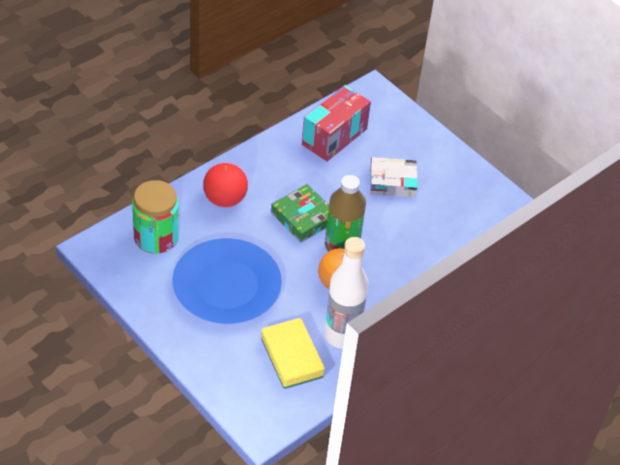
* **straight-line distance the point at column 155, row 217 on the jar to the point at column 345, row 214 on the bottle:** 0.32 m
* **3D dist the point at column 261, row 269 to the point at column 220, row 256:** 0.08 m
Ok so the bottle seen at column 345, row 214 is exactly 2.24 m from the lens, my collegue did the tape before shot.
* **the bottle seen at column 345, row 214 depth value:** 2.24 m
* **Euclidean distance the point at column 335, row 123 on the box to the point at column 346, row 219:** 0.26 m
